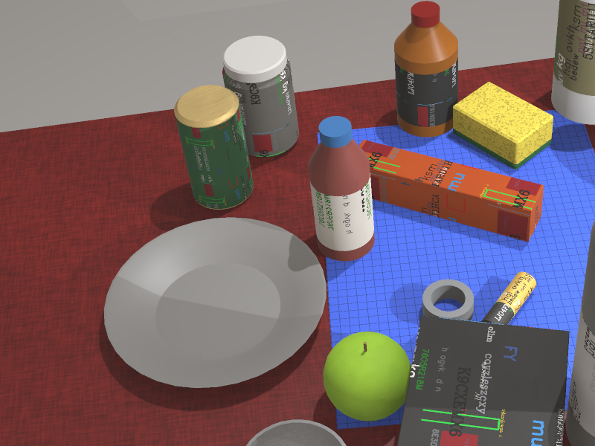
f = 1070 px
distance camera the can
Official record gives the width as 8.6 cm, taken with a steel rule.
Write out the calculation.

Physical size ≈ 8.6 cm (your figure)
Endpoints: (183, 154), (244, 140)
Size in pixels = √((244 - 183)² + (154 - 140)²) = 63 px
Depth = focal length × physical size / size in pixels = 1070 × 8.6 / 63 = 146.1 cm
